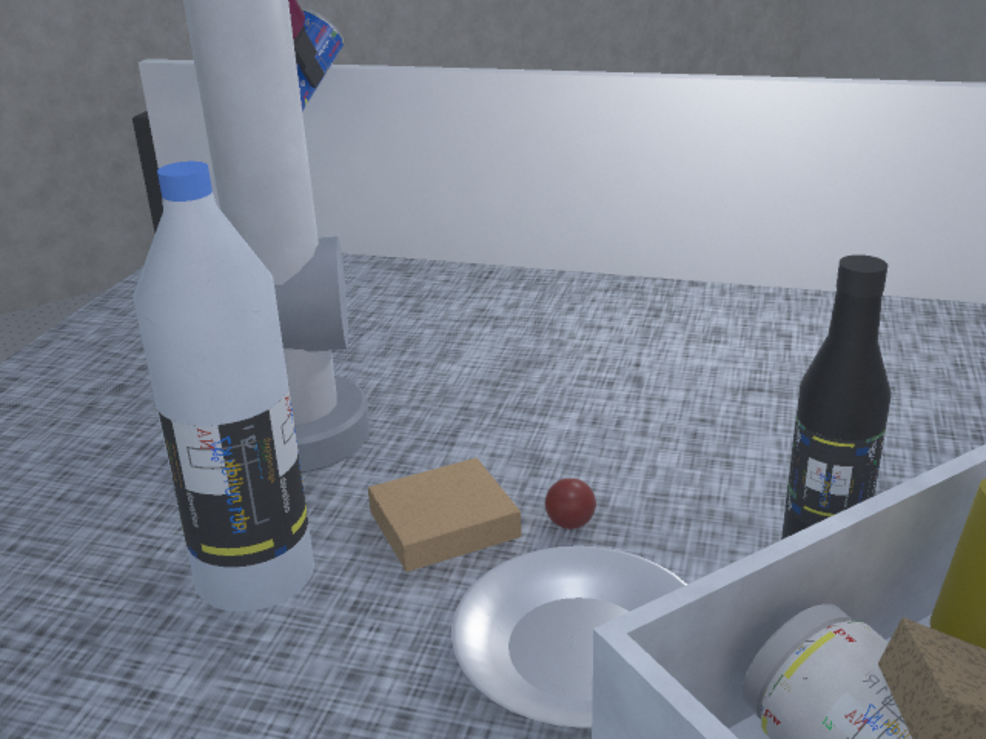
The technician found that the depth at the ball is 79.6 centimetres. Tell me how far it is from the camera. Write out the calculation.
Depth = 79.6 cm (your figure)
So the depth is 79.6 cm.
